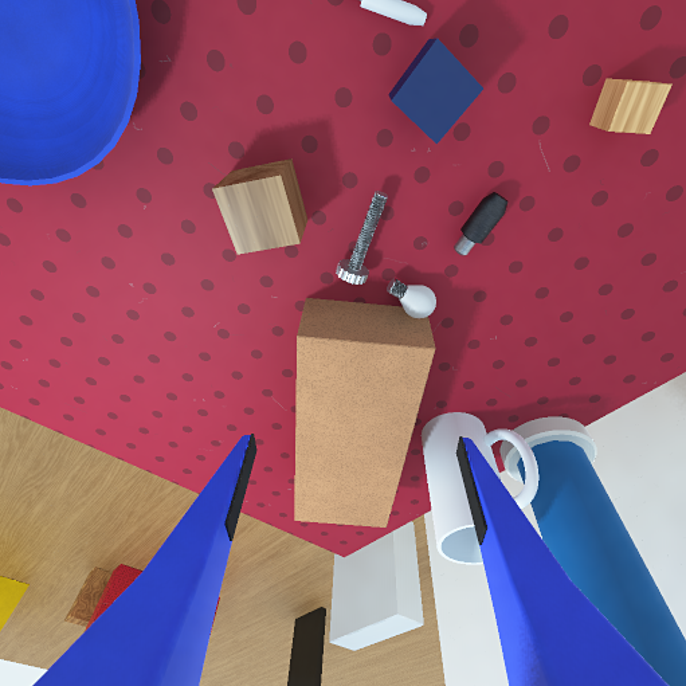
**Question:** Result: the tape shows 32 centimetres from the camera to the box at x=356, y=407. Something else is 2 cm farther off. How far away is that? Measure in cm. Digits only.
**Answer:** 34

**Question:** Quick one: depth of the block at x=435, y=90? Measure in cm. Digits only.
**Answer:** 20.4

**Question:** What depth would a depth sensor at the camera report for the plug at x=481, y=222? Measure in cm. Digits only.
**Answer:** 26.2

